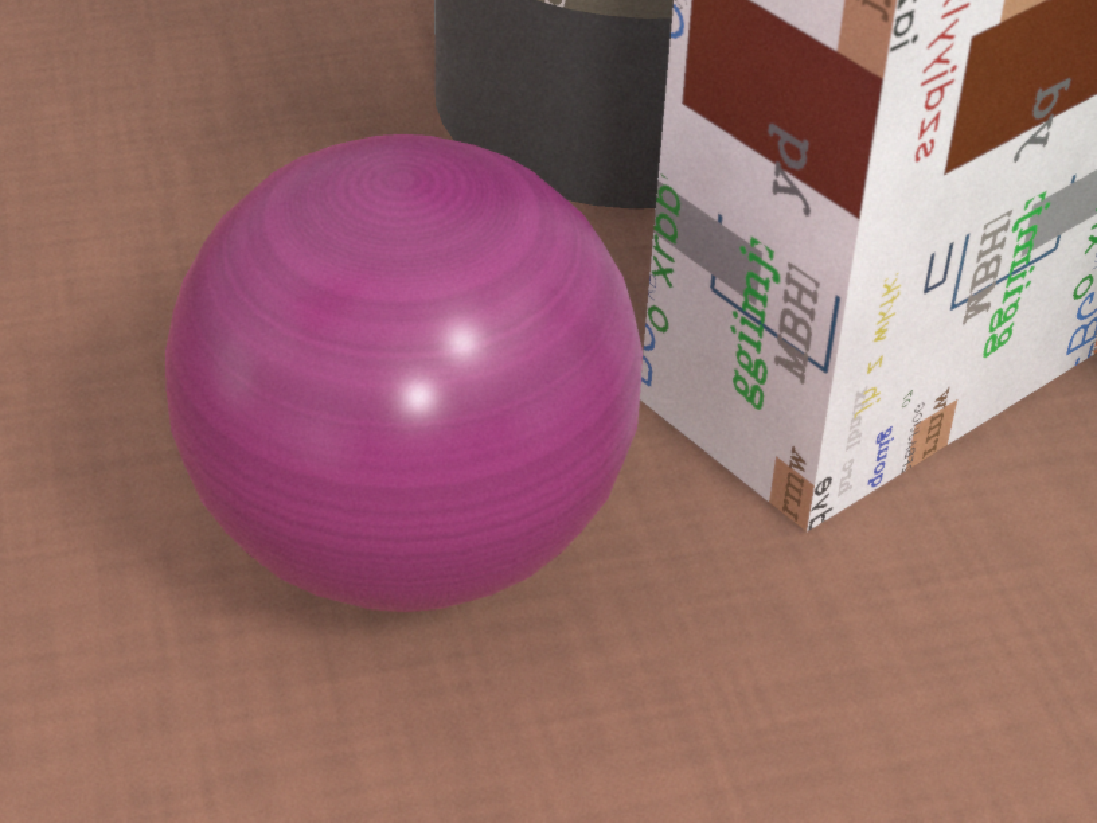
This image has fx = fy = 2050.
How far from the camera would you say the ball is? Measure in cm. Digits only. 25.5
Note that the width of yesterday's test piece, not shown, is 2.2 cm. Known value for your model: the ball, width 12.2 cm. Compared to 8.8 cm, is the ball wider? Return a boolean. True
